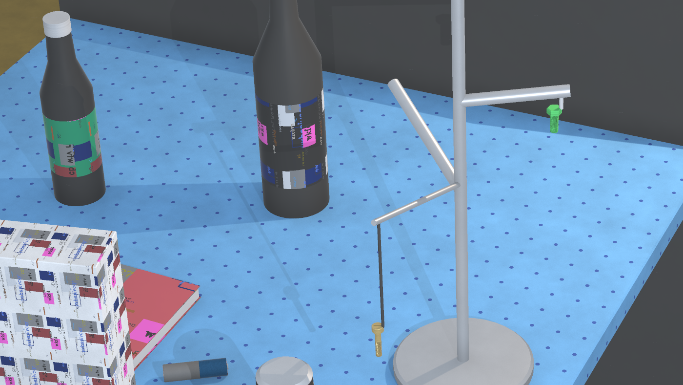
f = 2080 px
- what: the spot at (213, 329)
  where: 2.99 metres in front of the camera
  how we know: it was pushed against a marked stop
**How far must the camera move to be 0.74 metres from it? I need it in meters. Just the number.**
2.25

